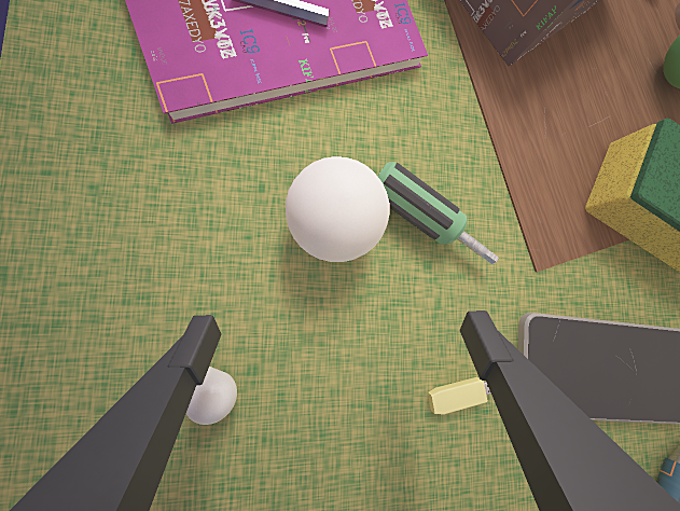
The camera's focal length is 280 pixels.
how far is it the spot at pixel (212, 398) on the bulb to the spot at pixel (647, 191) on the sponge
28.7 cm
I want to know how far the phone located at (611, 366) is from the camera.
19.5 cm
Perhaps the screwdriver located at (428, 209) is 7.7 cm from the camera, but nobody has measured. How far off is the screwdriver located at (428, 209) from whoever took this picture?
16.8 cm
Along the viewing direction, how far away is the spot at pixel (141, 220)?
16.5 cm
